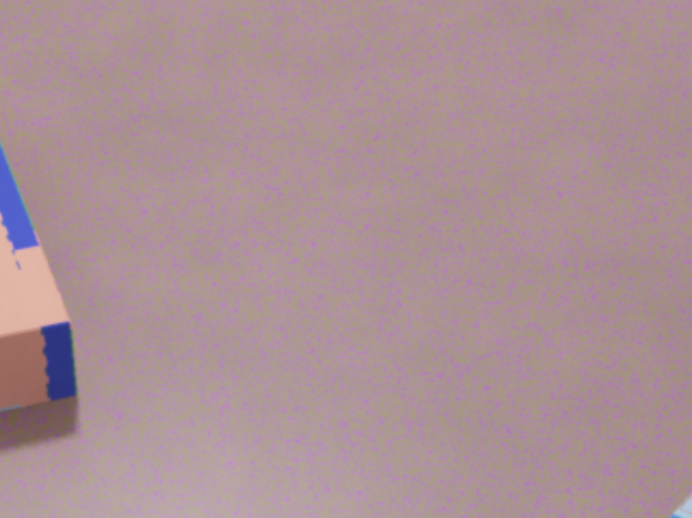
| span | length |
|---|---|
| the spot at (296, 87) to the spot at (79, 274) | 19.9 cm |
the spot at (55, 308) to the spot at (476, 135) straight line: 29.6 cm
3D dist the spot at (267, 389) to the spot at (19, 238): 14.3 cm
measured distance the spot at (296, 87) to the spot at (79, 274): 19.9 cm
